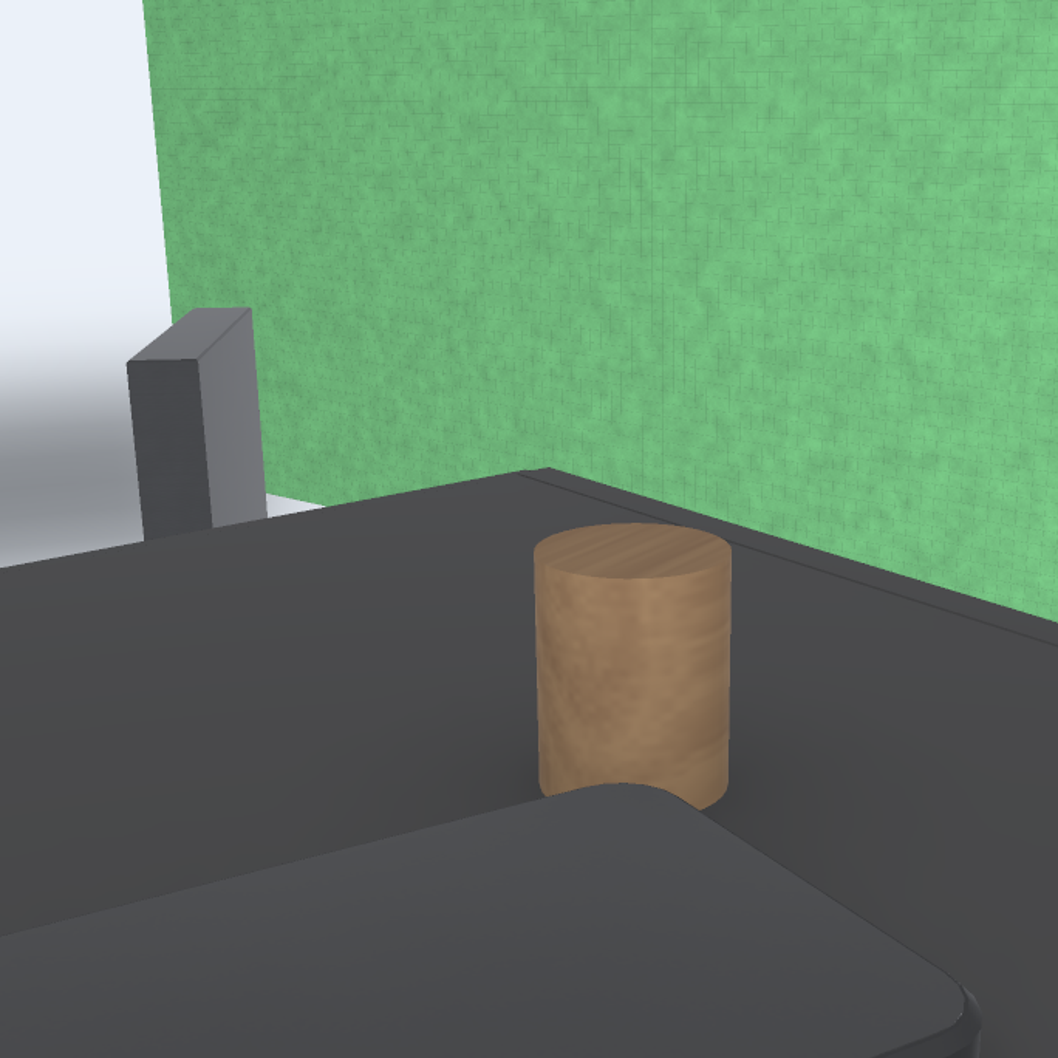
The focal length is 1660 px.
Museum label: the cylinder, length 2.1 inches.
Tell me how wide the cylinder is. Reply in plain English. 1.5 inches wide.
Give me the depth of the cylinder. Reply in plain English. It's 12.5 inches away.
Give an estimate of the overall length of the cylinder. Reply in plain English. 2.1 inches end to end.
